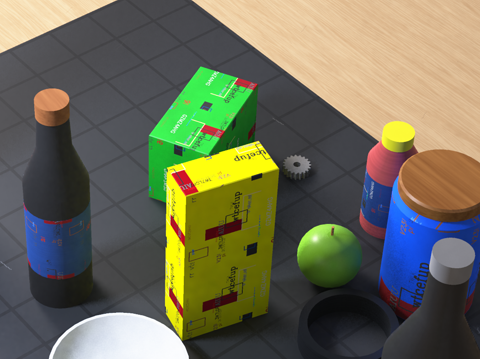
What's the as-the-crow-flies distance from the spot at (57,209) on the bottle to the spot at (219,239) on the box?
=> 0.15m.
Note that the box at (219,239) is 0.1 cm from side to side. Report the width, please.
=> 0.1 cm can't be right. It looks like about 0.1m.
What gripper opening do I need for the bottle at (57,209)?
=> 0.06m.
